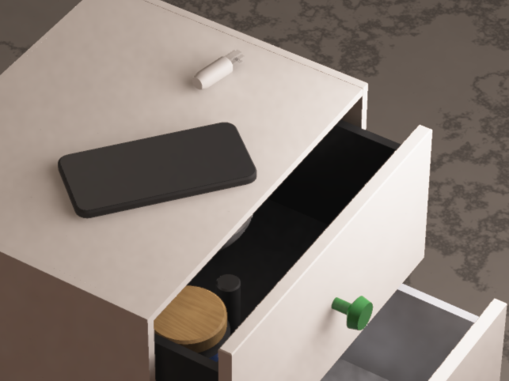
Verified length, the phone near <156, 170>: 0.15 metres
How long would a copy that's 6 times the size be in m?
0.9 metres.
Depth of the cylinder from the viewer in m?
Approximately 2.16 metres.
